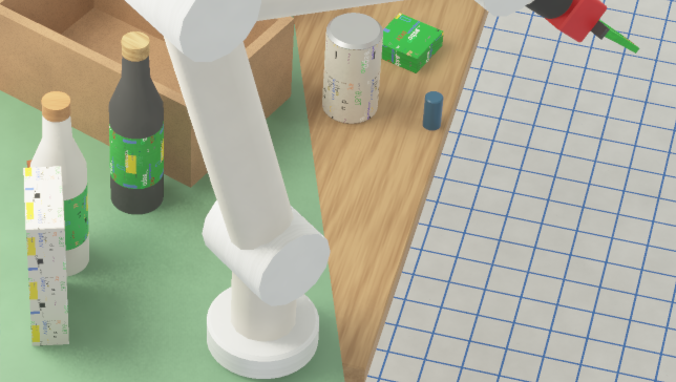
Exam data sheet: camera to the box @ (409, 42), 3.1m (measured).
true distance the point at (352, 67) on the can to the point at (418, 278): 1.08m.
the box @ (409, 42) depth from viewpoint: 3.1m.
